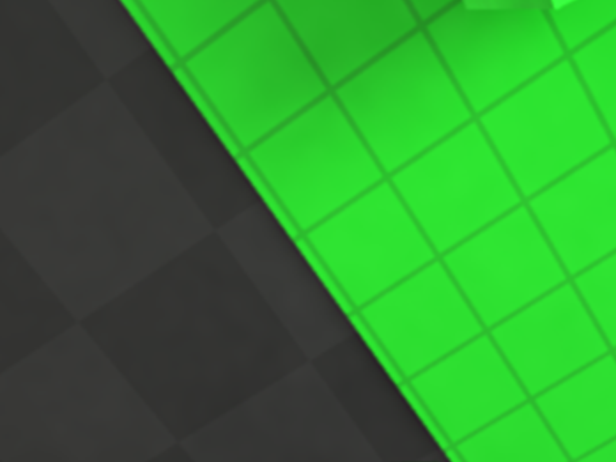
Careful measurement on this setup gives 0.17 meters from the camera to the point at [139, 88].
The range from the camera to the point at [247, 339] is 0.19 meters.
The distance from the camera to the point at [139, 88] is 0.17 meters.
